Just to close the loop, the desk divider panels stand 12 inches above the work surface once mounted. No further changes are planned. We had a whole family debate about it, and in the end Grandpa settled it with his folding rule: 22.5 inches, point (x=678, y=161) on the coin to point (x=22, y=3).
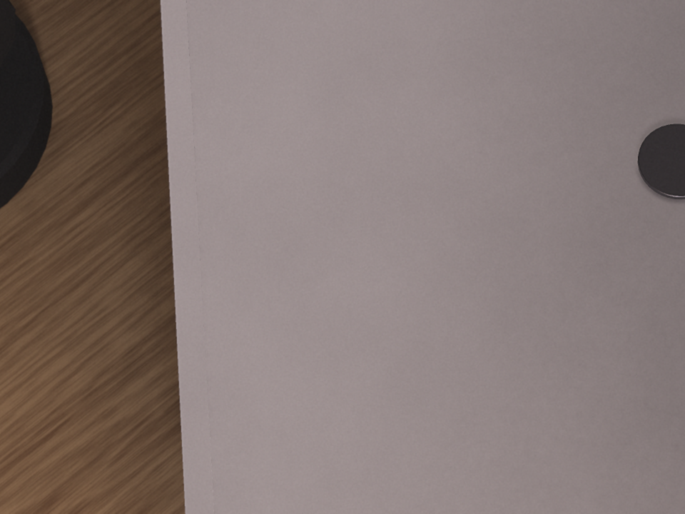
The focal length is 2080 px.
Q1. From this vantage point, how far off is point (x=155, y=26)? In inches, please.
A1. 44.1

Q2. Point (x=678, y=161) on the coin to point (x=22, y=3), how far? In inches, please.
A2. 22.5

